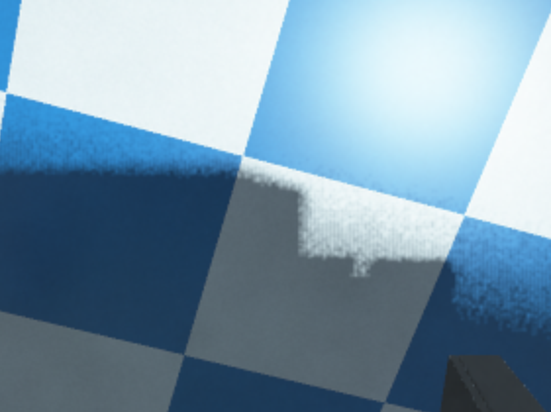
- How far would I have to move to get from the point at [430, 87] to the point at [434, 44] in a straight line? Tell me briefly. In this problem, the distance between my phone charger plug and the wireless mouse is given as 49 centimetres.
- Around 0.9 centimetres, point to point.
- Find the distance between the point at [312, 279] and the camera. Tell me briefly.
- Close to 15.7 centimetres.
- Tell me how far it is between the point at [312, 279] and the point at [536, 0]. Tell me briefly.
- About 7.2 centimetres, straight-line.
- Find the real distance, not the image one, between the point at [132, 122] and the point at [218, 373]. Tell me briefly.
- Somewhere around 6.3 centimetres.
